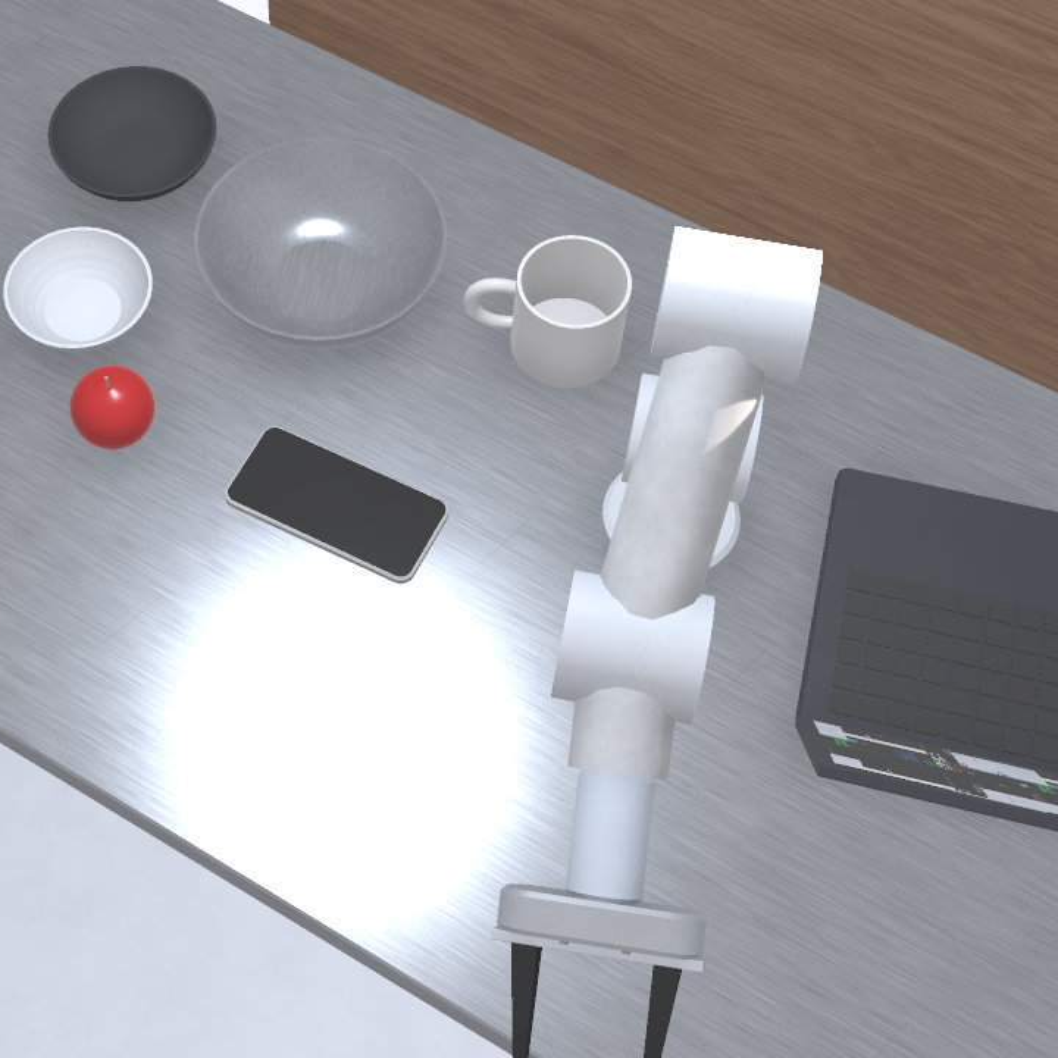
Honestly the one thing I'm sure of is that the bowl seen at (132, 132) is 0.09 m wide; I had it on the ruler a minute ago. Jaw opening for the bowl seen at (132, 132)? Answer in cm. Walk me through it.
Real size ~ 9.0 cm, as given
So the width is 9.0 cm.
